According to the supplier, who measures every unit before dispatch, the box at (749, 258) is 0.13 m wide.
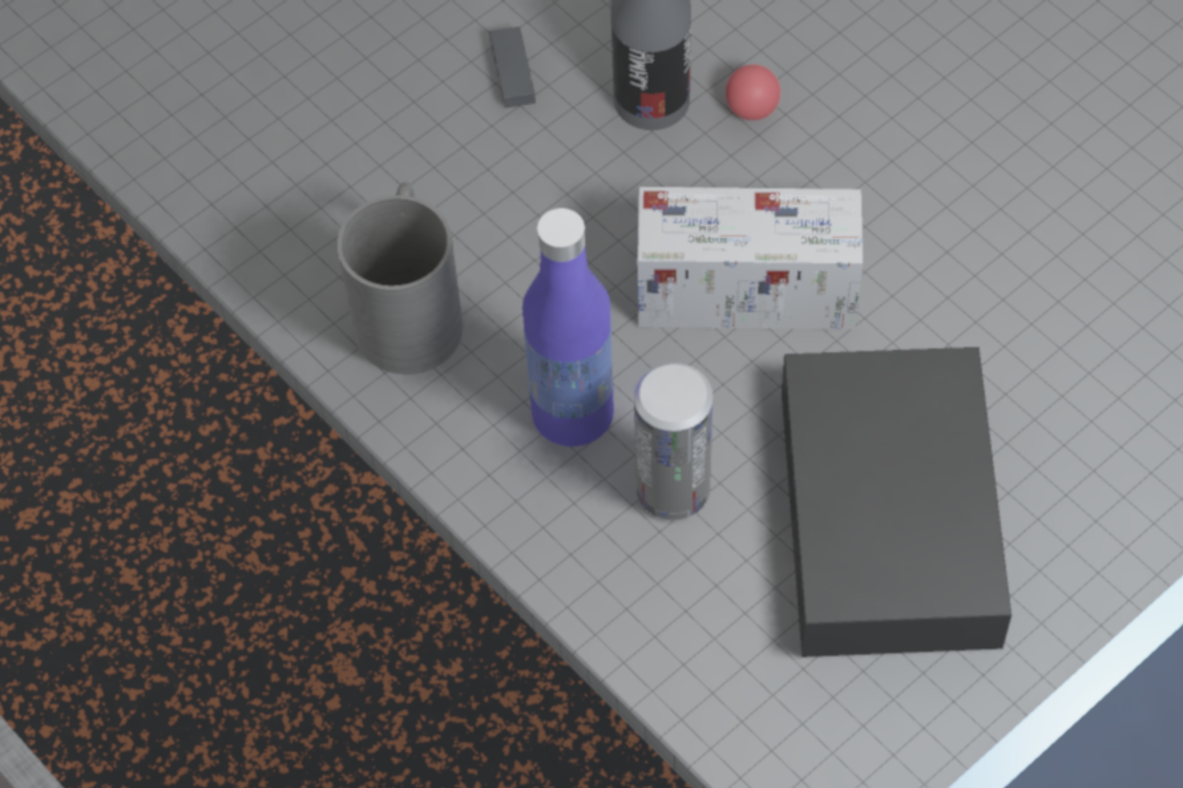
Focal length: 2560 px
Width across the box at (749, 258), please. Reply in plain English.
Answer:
0.13 m wide.
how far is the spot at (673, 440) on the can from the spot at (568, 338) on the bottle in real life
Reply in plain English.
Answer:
It comes to 0.12 m.
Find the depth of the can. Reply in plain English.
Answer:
That's 2.15 m.
